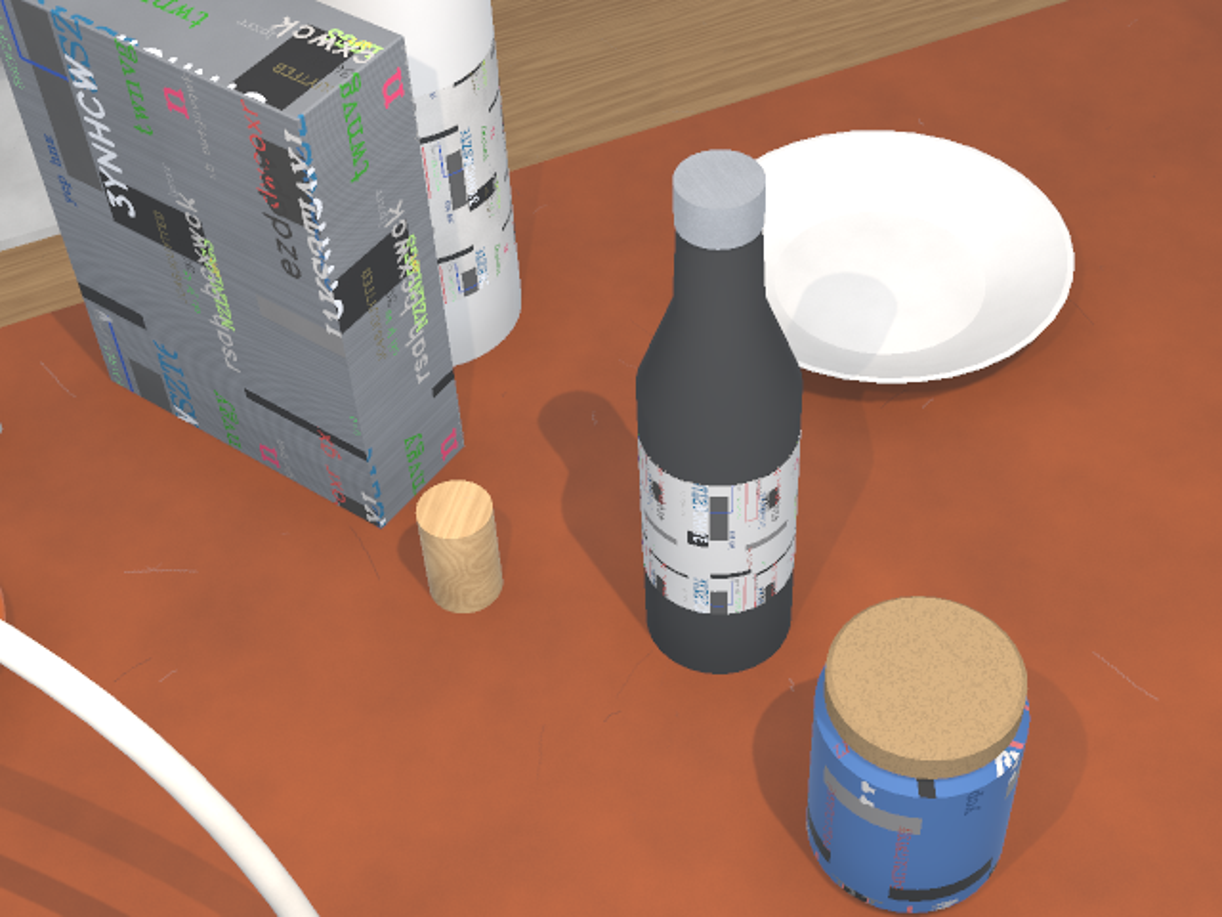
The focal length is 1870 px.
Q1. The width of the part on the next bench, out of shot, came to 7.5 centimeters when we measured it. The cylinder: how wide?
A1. 3 centimeters

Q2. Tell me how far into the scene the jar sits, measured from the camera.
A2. 60.3 centimeters

